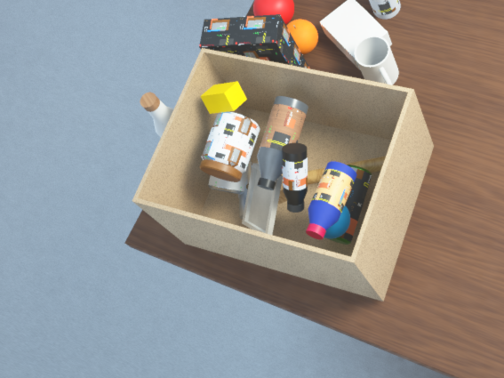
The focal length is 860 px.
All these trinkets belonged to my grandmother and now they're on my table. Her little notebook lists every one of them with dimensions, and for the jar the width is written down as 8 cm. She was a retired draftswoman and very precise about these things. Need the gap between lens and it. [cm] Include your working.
Real size = 8.0 cm (from the question)
Edge pixels: (208, 139), (251, 154)
Apparent size = √((251 - 208)² + (154 - 139)²) = 46 px
Distance = focal length · real size / apparent size = 860 · 8.0 / 46 = 149.6 cm
